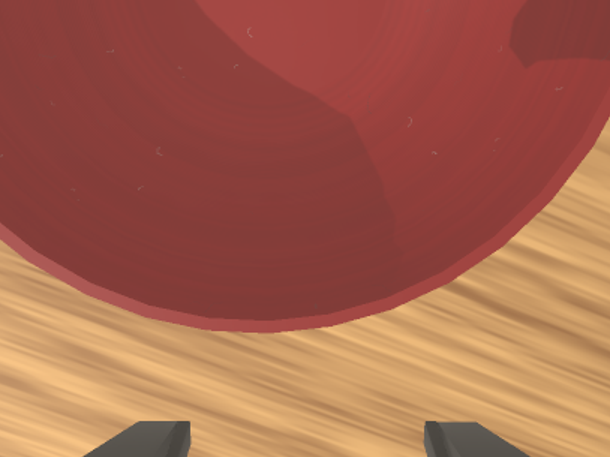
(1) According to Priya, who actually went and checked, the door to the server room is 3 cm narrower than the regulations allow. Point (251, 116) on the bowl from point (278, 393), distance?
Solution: Around 8.7 cm.
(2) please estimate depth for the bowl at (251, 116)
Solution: Depth: 18 cm.
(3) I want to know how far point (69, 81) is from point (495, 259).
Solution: Looks like 12.8 cm.
